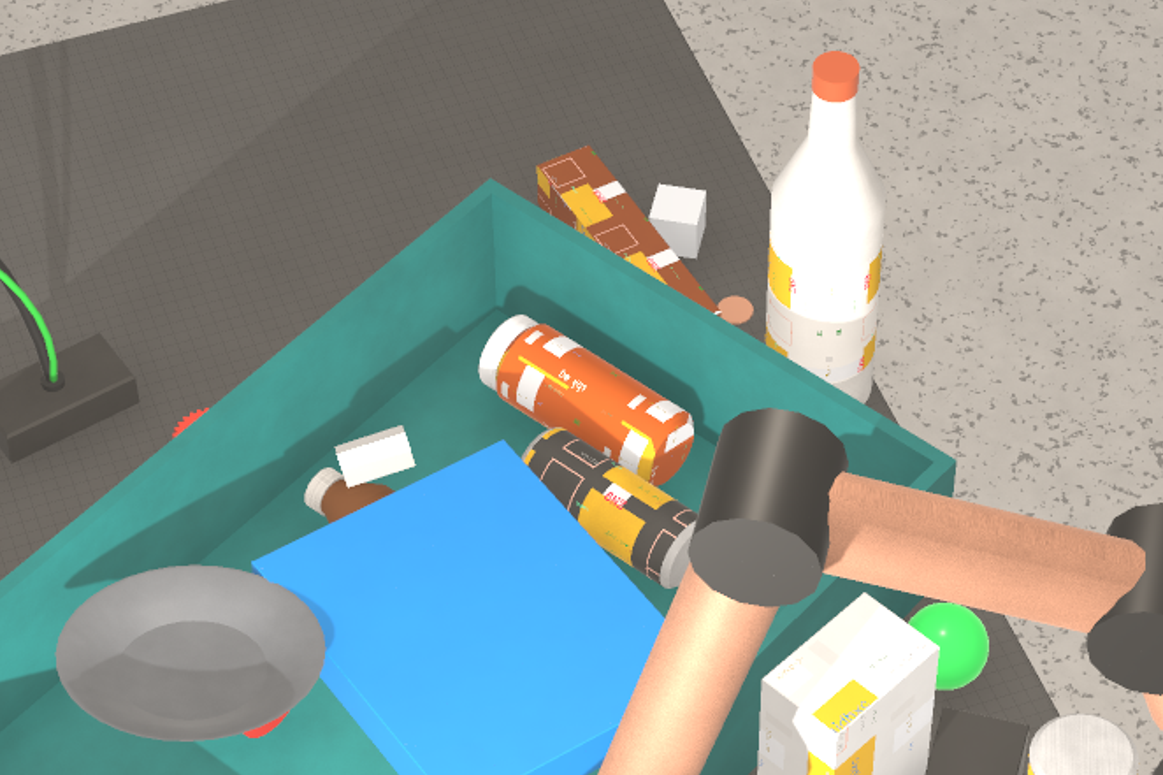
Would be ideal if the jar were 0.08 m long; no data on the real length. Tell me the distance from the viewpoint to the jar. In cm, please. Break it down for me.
Physical span ≈ 16.0 cm
Opposite edges: (488, 339), (684, 461)
Span in the image = √((684 − 488)² + (461 − 339)²) = 231 px
Focal length ≈ 3540 px
Distance from the camera = focal length × physical span ÷ span in the image = 3540 × 16.0 ÷ 231 = 245.2 cm
